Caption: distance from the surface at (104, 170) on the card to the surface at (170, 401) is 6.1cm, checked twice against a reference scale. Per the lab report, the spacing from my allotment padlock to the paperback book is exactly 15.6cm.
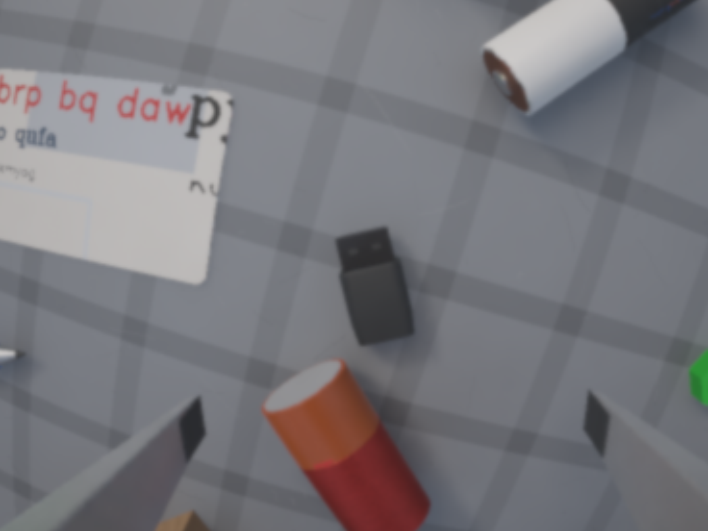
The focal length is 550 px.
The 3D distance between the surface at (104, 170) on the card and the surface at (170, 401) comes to 6.1cm.
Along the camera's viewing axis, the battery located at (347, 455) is 11.1cm out.
